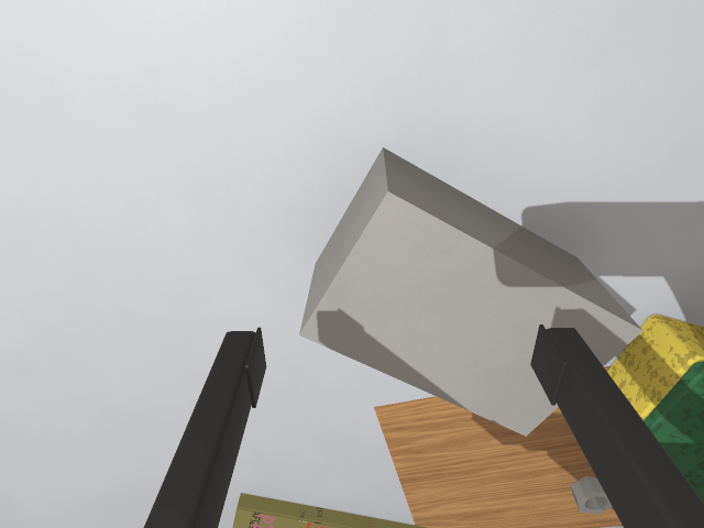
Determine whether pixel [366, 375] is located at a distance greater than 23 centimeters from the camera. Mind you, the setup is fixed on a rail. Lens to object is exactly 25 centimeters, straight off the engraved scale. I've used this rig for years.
Yes
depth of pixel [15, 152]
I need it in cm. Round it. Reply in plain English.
It's 19 centimeters away.
